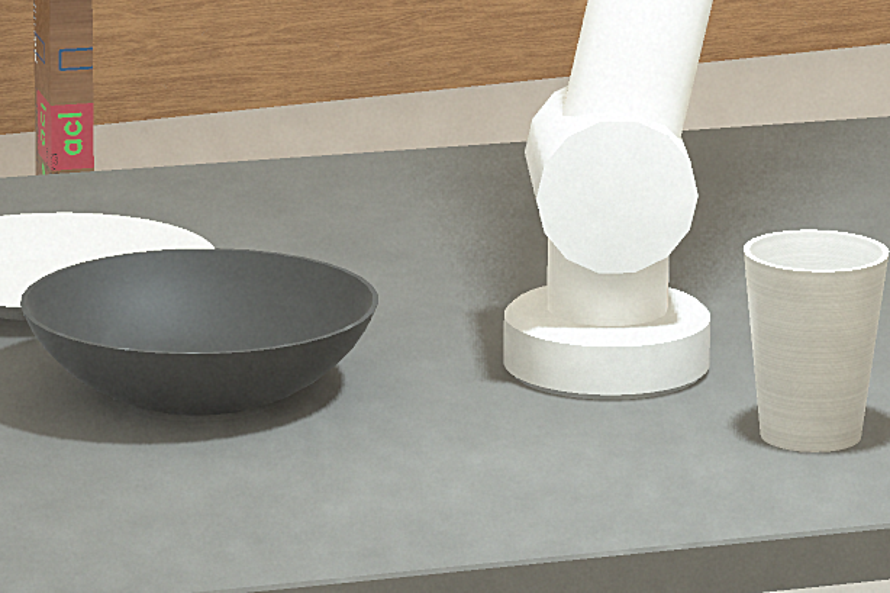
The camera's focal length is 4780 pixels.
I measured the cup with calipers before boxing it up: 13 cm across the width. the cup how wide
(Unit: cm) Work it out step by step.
True span ≈ 13.0 cm (as stated)
No estimate is needed, so the answer is 13.0 cm.
